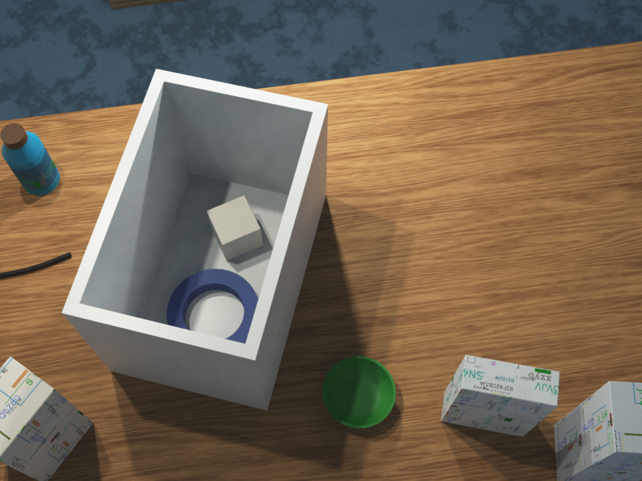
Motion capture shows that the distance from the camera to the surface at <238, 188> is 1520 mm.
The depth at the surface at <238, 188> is 1520 mm.
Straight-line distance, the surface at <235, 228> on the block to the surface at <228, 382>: 283 mm.
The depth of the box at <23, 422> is 1133 mm.
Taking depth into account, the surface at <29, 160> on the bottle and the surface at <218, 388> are 505 mm apart.
